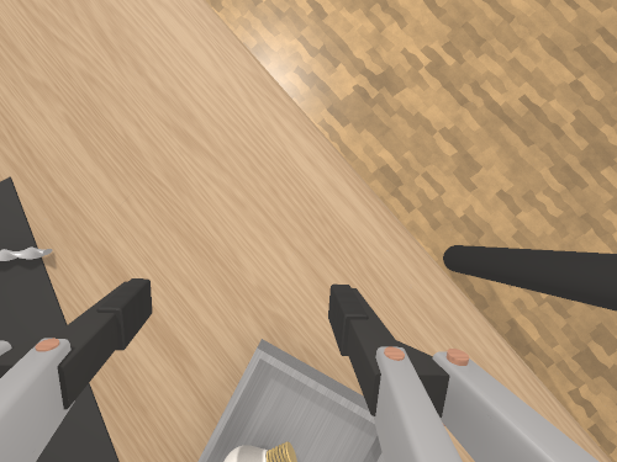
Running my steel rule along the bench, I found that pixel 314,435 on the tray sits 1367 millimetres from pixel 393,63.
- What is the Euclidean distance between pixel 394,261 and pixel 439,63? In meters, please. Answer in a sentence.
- Going straight from pixel 394,261 to pixel 439,63 covers 1.319 metres.
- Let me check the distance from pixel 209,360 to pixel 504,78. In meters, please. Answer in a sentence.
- Pixel 209,360 and pixel 504,78 are 1.482 metres apart.
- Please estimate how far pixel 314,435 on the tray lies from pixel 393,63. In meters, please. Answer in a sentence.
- The direct distance between pixel 314,435 on the tray and pixel 393,63 works out to 1.367 metres.
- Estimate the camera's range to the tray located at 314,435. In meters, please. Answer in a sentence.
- The camera depth at the tray located at 314,435 is 0.228 metres.
